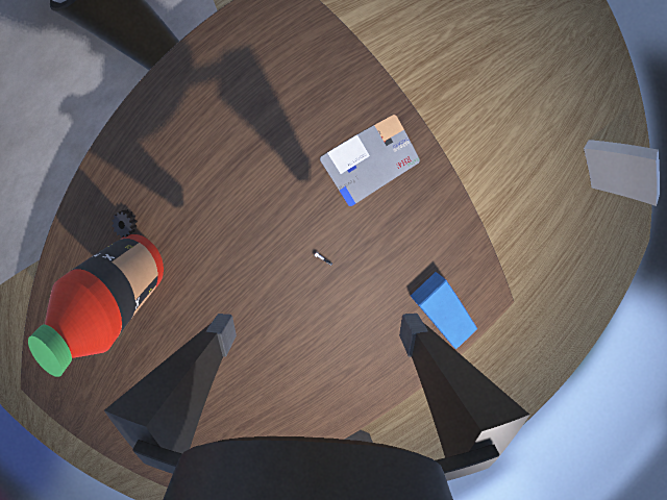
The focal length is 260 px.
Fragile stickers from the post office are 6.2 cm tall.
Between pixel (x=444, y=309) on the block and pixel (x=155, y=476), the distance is 73 cm.
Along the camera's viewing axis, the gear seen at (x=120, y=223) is 19 cm out.
